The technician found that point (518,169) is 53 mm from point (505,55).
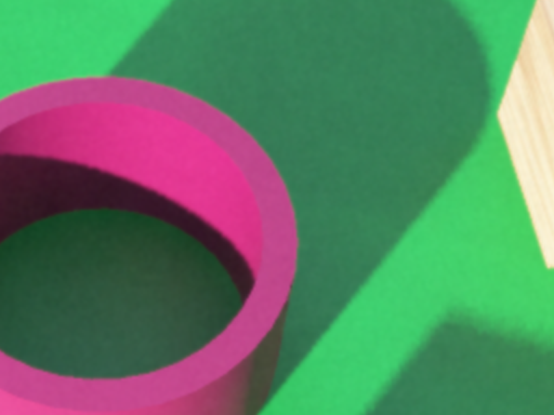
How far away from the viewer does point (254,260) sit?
525 mm

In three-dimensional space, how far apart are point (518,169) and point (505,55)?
53 mm

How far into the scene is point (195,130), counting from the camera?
519 mm

